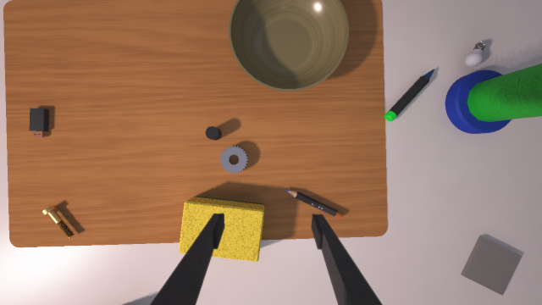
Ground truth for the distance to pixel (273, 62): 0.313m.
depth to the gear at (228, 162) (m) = 0.303
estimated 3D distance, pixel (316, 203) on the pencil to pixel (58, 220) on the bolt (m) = 0.345
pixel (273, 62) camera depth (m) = 0.313
